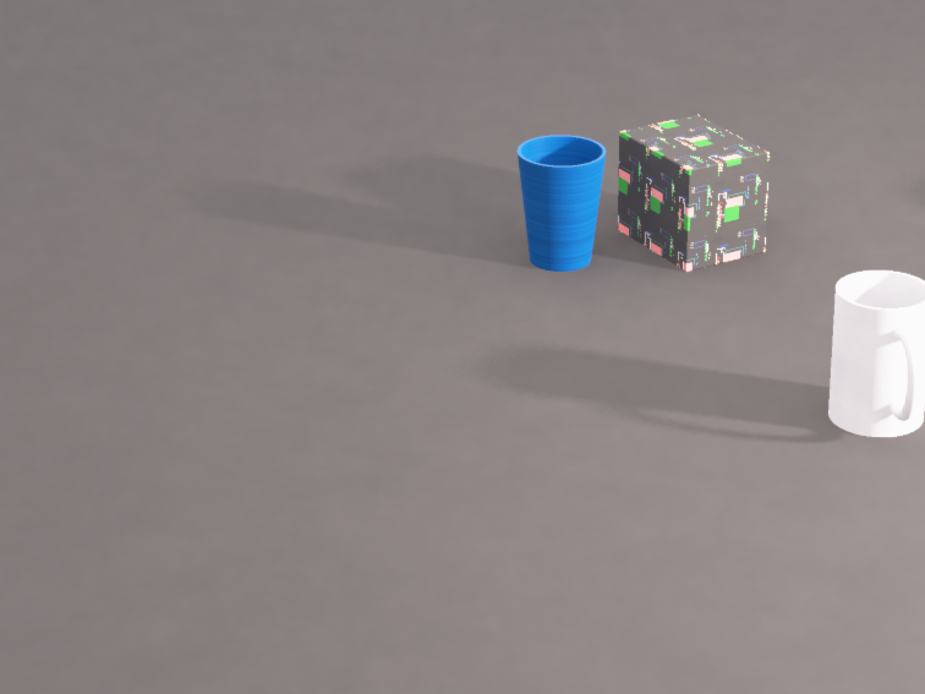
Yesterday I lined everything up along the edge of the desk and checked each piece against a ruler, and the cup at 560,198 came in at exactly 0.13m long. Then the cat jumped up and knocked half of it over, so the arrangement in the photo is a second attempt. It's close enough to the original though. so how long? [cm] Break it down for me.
Real size = 13.0 cm, as given
So the length is 13.0 cm.
